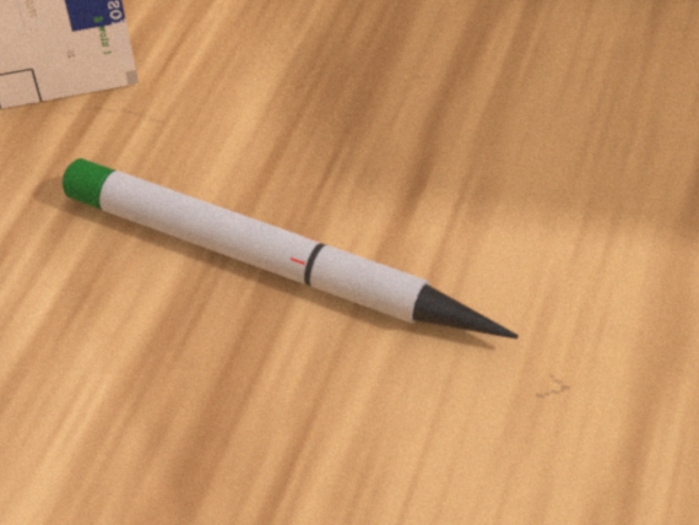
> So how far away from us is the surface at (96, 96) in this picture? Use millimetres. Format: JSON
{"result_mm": 283}
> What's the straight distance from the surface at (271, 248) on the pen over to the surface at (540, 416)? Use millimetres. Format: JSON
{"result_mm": 58}
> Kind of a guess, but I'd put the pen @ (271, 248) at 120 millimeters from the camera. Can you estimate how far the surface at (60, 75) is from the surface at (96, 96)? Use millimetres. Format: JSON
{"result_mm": 9}
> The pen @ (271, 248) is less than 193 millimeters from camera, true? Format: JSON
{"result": false}
